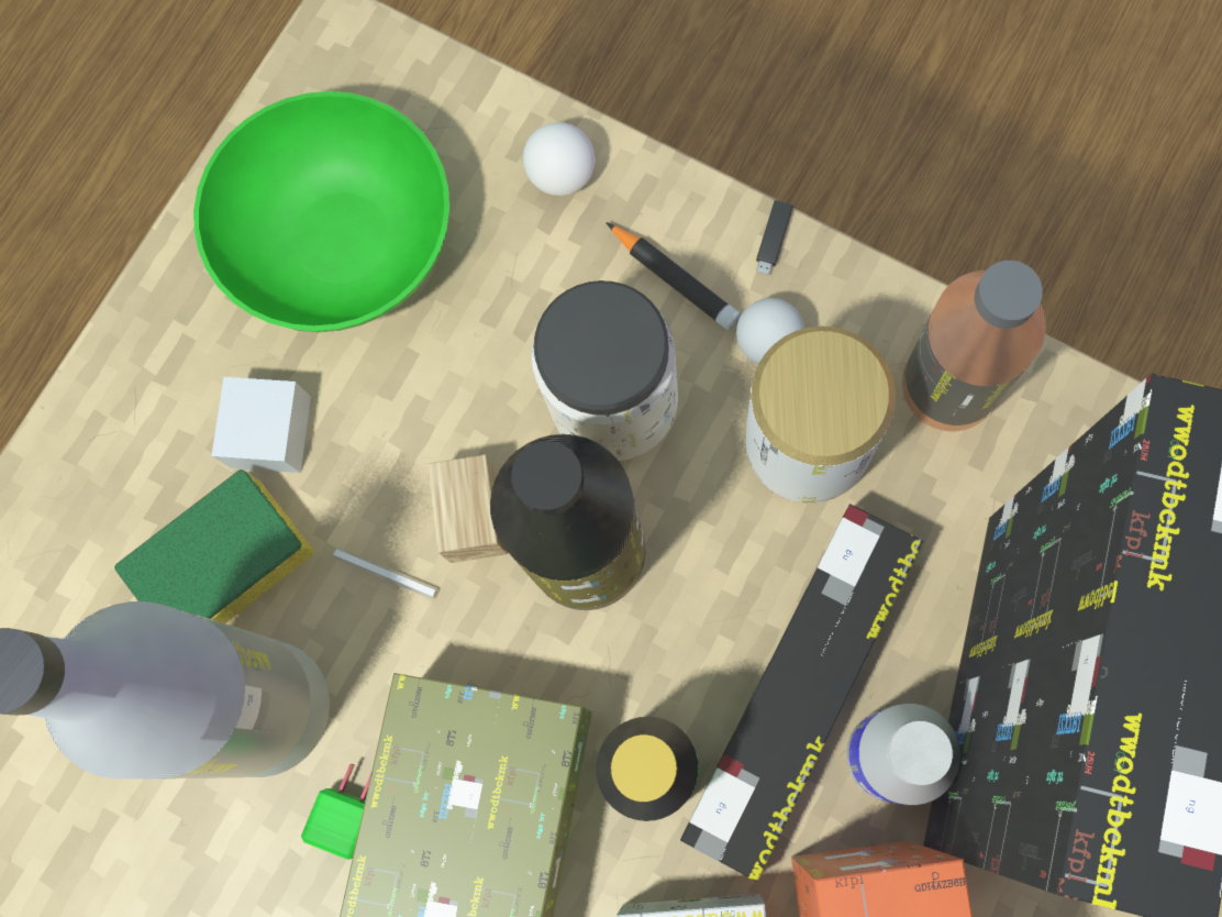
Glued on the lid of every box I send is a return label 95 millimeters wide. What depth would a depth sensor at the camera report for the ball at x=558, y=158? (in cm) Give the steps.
Real span ≈ 4.1 cm
Edge pixels: (523, 158), (593, 158)
Span in pixels = 593 - 523 = 70 px
Focal length ≈ 1410 px
Depth = focal length * real span / span in pixels = 1410 * 4.1 / 70 = 82.6 cm
